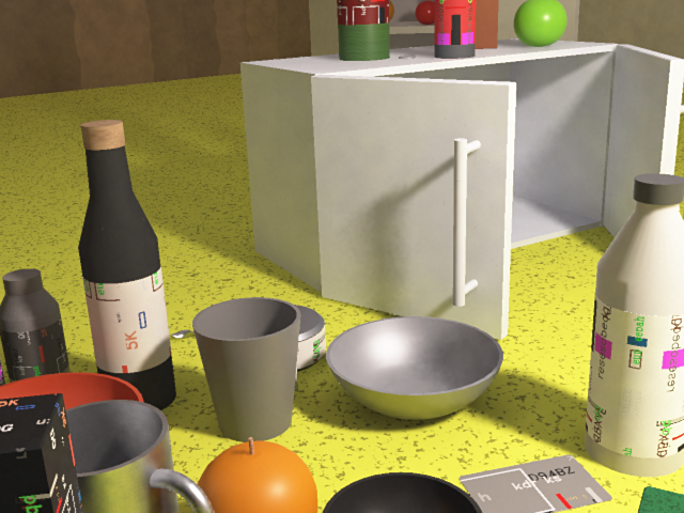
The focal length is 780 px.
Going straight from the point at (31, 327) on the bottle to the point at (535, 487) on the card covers 16.4 in.
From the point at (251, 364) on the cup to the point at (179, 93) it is 86.4 in.
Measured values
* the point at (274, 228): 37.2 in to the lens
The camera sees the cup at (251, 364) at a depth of 21.9 in.
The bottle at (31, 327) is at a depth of 25.4 in.
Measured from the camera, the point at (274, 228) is 37.2 in away.
